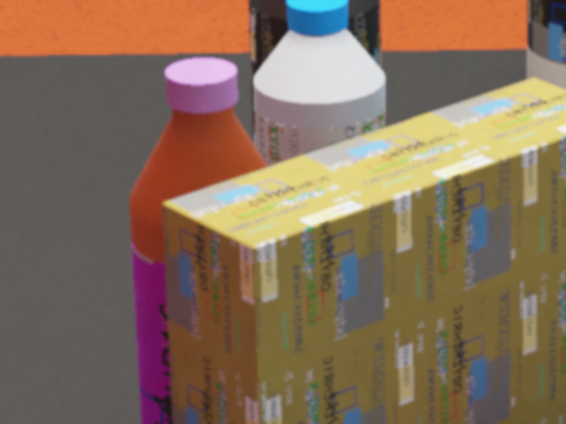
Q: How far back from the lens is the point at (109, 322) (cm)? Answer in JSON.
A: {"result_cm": 150}
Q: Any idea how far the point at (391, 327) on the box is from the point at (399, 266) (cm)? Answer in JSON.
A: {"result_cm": 3}
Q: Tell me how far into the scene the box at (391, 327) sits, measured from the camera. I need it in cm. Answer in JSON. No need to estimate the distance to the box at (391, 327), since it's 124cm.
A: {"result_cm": 124}
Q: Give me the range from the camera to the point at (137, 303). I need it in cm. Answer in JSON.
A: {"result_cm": 131}
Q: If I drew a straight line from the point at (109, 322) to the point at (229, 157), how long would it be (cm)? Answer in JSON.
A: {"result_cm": 24}
